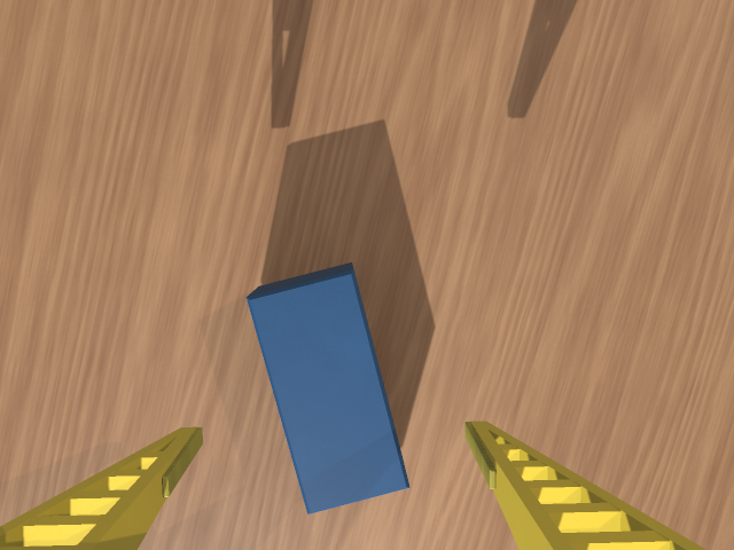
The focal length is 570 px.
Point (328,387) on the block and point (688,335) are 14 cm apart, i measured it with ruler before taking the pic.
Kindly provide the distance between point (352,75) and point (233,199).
6.2 cm

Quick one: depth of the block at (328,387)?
18.3 cm

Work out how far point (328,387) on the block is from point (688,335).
14 cm

